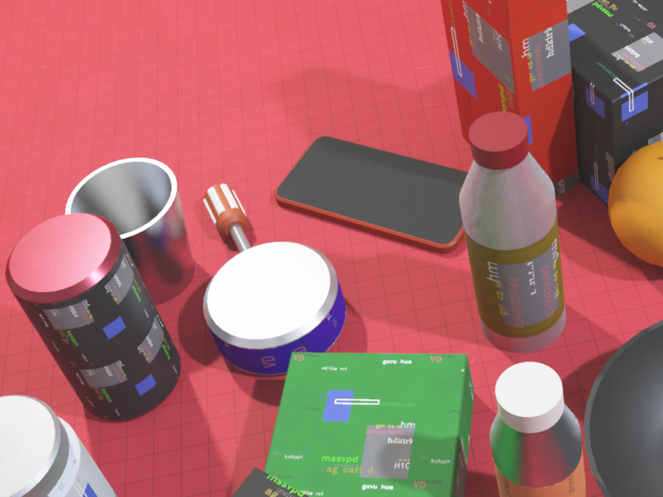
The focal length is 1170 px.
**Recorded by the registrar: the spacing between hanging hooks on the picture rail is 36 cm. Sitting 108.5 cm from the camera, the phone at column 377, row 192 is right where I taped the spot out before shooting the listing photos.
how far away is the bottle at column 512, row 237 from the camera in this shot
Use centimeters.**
84.2

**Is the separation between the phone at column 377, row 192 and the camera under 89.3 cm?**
No.

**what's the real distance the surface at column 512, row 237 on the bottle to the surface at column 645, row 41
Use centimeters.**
24.5

